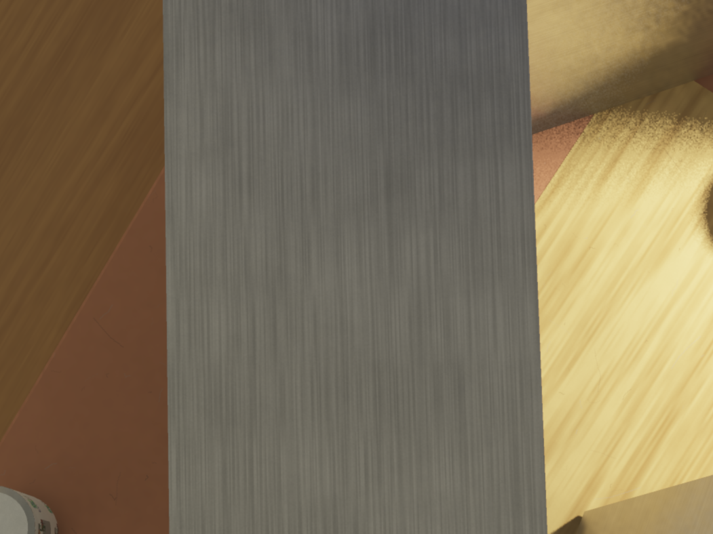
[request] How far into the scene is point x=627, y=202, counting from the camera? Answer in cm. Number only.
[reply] 148.3
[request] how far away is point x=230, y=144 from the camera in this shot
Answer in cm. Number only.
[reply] 94.1
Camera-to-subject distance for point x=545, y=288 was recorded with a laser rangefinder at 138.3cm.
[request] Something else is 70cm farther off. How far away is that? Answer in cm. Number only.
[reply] 208.3
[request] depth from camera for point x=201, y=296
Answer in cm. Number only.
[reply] 87.4
